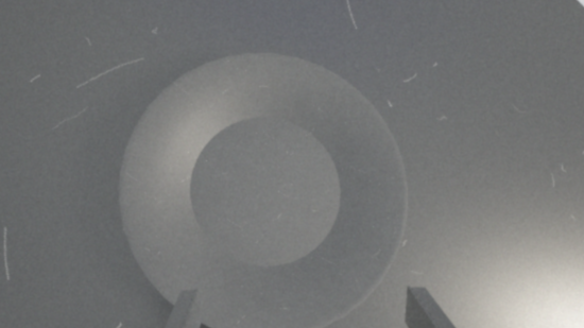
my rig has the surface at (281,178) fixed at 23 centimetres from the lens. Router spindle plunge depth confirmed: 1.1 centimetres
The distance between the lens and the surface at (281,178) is 23 centimetres.
